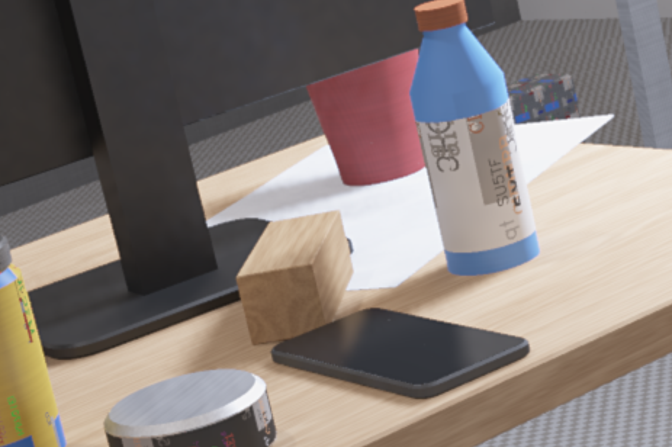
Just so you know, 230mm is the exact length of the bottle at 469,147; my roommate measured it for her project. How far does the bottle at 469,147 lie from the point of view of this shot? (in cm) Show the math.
Actual size: about 23.0 cm (given)
Edge pixels: (438, 0), (495, 271)
Size in pixels = sqrt((495 - 438)^2 + (271 - 0)^2) = 277 px
Focal length: about 2390 px
Distance from the camera = focal length * actual size / size in pixels = 2390 * 23.0 / 277 = 198.4 cm
